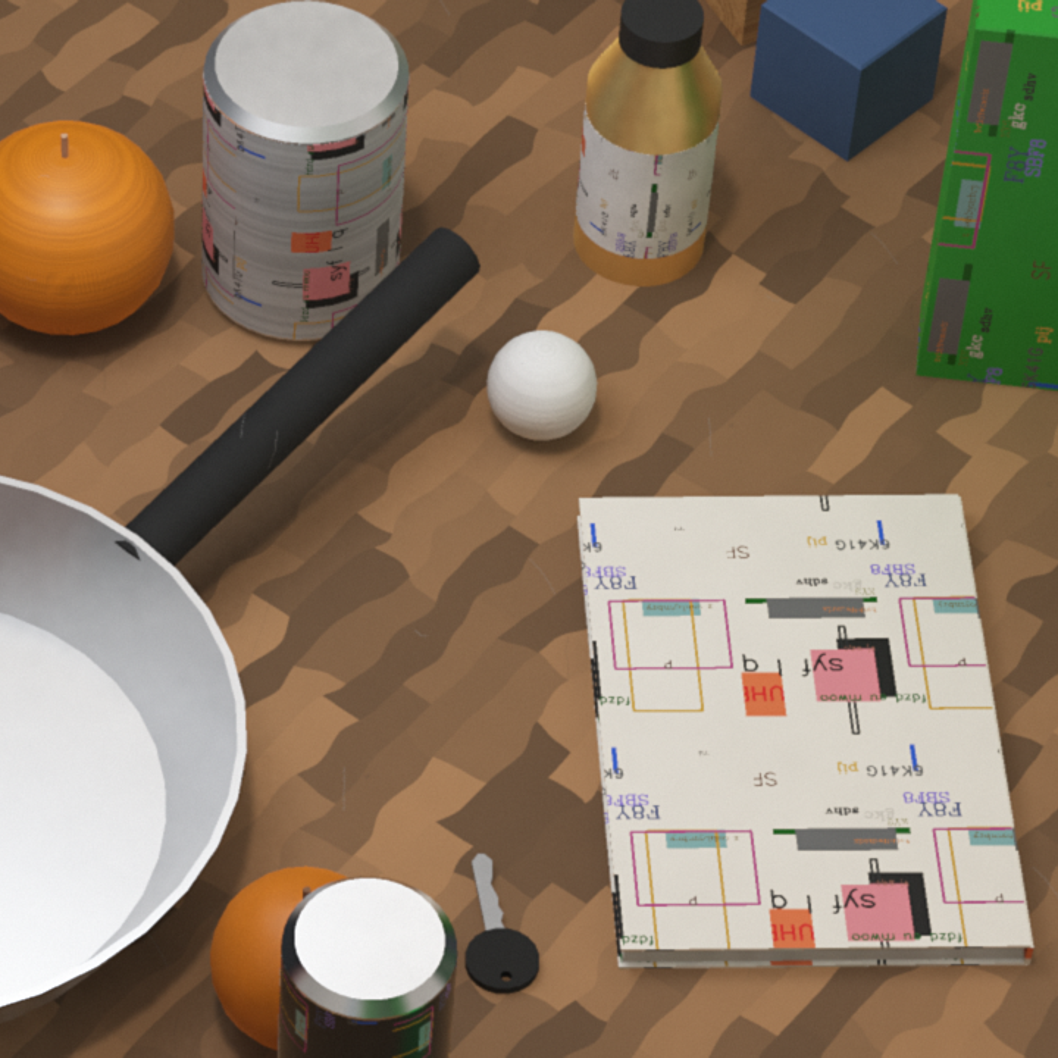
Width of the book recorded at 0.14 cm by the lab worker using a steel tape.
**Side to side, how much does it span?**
0.14 cm can't be right. It looks like about 0.14 m.

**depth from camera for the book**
Roughly 1.66 m.

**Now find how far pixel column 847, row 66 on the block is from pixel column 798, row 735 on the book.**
It comes to 0.3 m.

